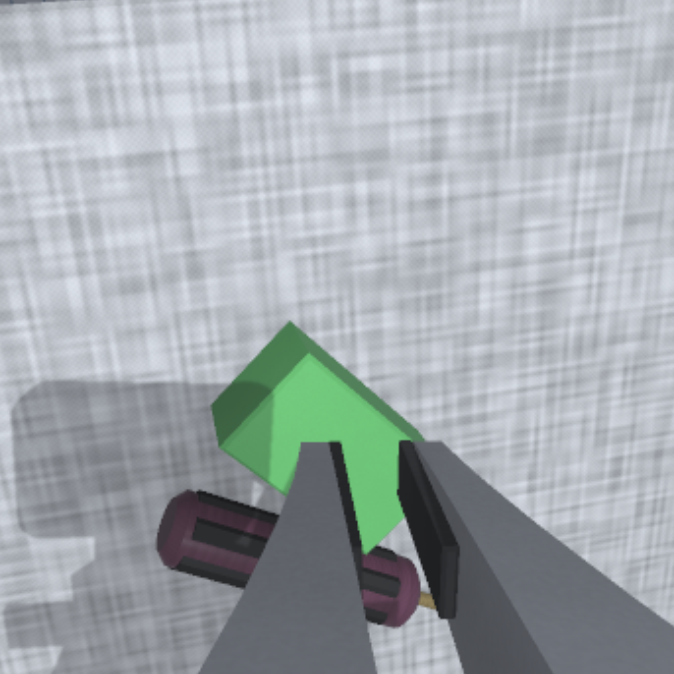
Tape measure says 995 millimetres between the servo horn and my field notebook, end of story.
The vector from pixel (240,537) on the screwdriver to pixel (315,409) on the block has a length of 44 millimetres.
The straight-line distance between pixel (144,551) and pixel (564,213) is 155 millimetres.
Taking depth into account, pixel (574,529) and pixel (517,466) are 36 millimetres apart.
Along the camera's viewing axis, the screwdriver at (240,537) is 188 millimetres out.
